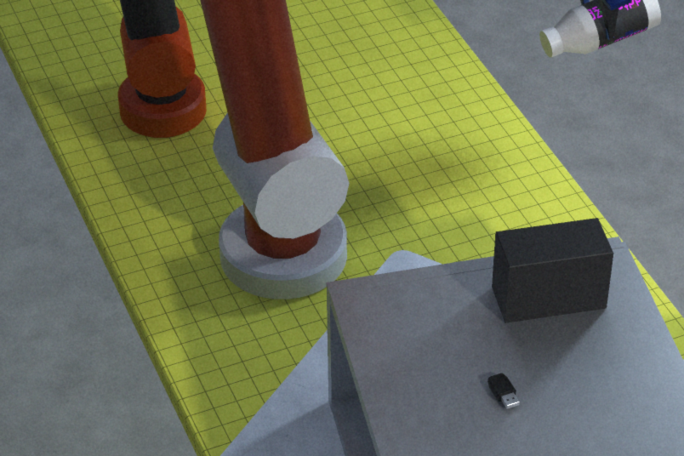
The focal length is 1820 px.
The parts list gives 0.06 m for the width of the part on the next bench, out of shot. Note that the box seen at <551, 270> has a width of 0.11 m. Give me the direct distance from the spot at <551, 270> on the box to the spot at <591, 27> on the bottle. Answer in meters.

~0.4 m

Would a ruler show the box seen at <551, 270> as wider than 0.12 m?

no

